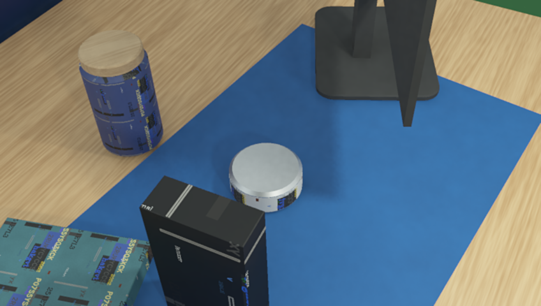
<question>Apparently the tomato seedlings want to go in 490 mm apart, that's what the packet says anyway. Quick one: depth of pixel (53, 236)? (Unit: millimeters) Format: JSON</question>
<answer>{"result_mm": 646}</answer>
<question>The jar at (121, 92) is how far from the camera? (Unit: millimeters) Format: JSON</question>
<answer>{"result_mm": 678}</answer>
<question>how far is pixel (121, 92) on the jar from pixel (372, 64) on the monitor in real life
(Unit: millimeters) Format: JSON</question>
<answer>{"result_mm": 367}</answer>
